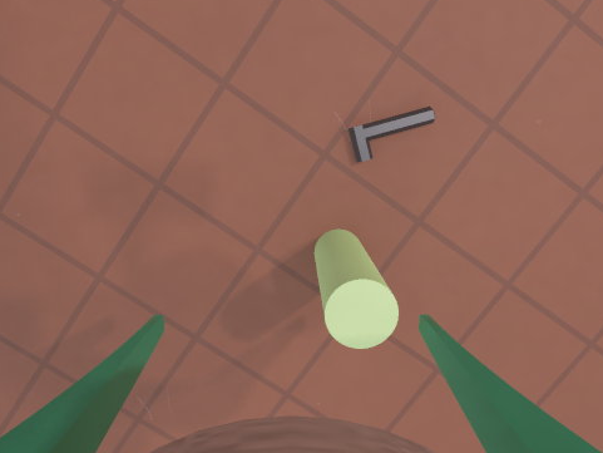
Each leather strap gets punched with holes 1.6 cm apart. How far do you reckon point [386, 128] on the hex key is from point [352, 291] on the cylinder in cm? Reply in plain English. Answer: The Euclidean distance from point [386, 128] on the hex key to point [352, 291] on the cylinder measures 8.6 cm.
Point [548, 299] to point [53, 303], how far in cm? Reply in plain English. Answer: In the real scene, point [548, 299] and point [53, 303] are separated by 25.9 cm, point to point.
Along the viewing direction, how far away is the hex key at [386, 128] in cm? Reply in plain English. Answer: Along the camera's viewing axis, the hex key at [386, 128] is 17.5 cm out.
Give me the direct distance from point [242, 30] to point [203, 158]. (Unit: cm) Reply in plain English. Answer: The direct distance between point [242, 30] and point [203, 158] works out to 6.3 cm.
